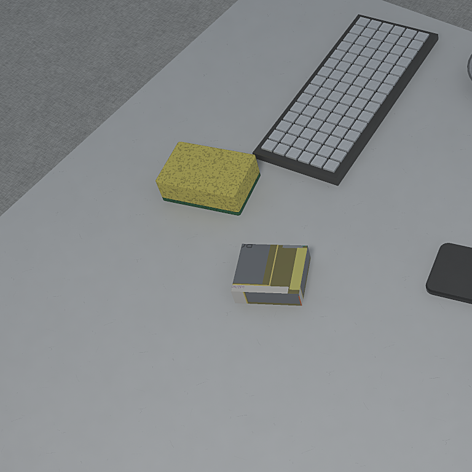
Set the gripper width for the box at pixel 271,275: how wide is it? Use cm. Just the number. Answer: 8.6
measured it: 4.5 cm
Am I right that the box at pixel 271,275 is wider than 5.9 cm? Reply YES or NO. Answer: NO
